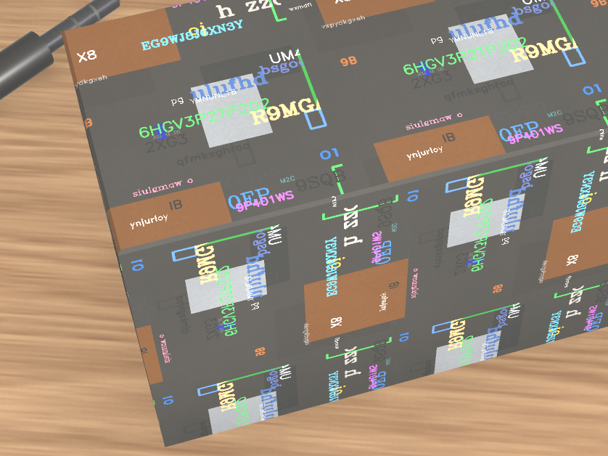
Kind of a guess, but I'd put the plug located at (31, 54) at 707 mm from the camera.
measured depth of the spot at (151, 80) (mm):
317
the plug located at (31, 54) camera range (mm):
430
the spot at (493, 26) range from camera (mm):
323
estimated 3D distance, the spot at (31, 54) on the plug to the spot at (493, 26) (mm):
166
